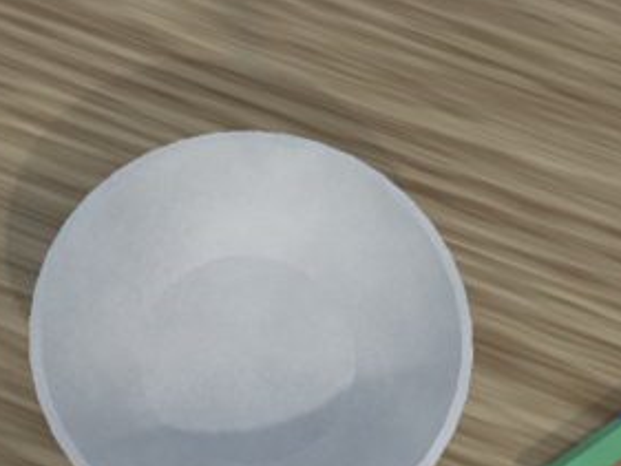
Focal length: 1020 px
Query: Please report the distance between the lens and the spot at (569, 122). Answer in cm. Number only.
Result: 35.8
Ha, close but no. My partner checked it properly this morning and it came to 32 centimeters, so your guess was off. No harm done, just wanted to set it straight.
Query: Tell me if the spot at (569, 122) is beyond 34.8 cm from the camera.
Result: No
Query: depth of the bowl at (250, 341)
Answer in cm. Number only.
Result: 27.4
